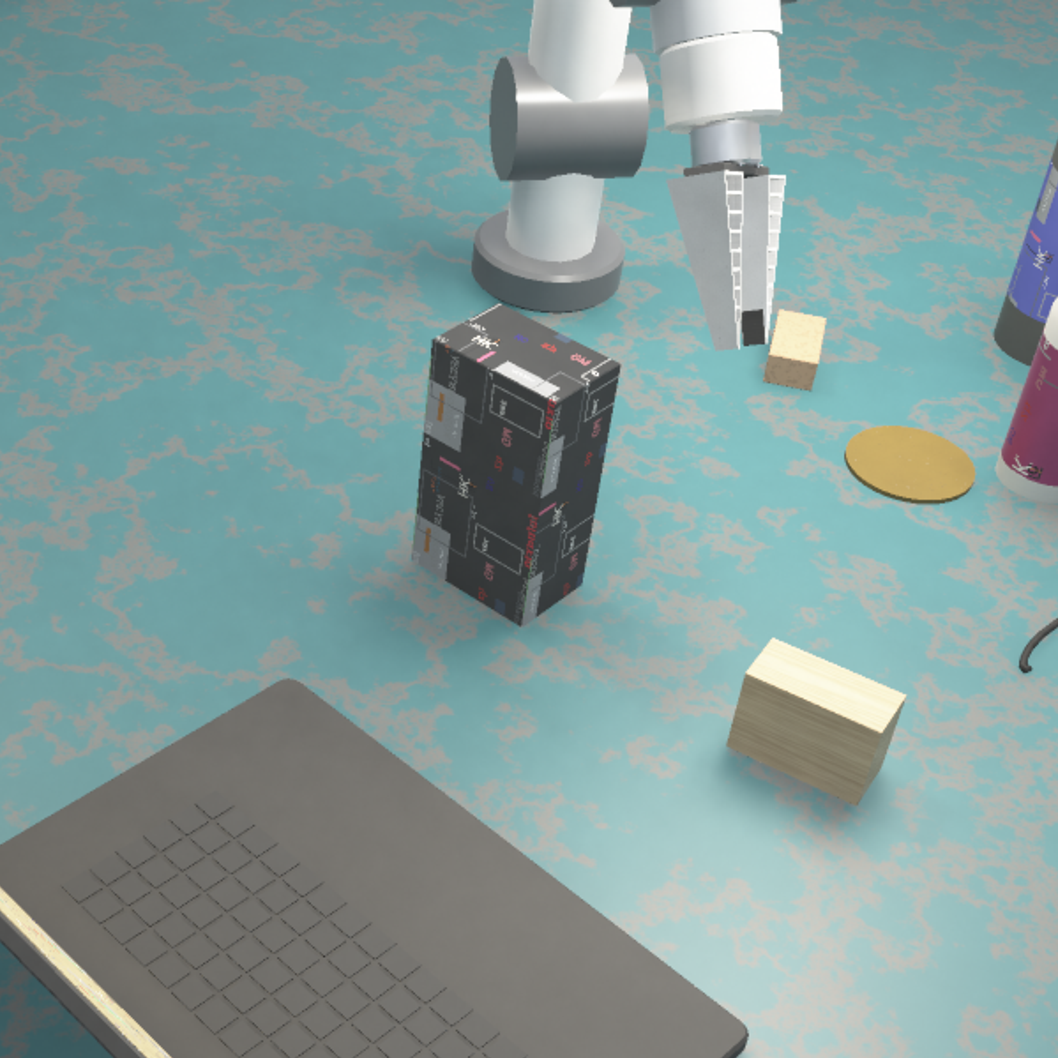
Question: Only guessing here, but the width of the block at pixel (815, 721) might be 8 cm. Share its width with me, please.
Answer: That'd be about 8.9 cm.

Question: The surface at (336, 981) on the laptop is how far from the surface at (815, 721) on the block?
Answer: Around 33 cm.

